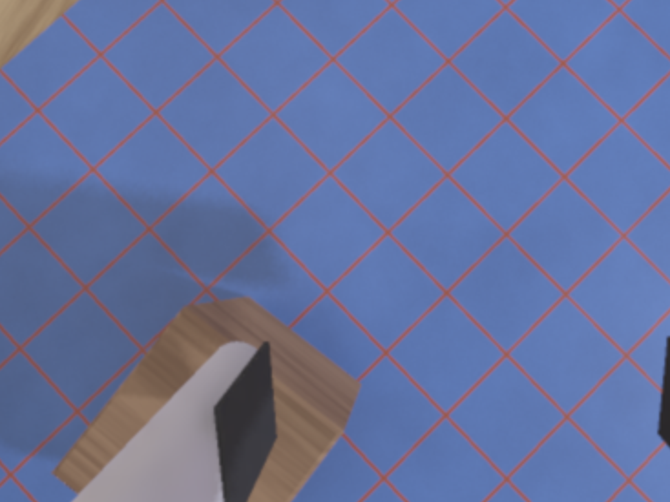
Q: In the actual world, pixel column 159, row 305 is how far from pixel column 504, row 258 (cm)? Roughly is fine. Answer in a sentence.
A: A string stretched from pixel column 159, row 305 to pixel column 504, row 258 would measure 12 centimeters.
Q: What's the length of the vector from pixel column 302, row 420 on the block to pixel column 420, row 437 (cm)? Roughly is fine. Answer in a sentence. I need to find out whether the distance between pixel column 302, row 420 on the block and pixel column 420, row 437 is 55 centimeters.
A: The distance from pixel column 302, row 420 on the block to pixel column 420, row 437 is 6 centimeters.
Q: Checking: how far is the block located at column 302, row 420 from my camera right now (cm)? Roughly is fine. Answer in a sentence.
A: The camera depth at the block located at column 302, row 420 is 11 centimeters.
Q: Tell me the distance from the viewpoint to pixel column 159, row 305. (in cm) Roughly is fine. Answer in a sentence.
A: In camera coordinates, pixel column 159, row 305 has a depth of 16 centimeters.
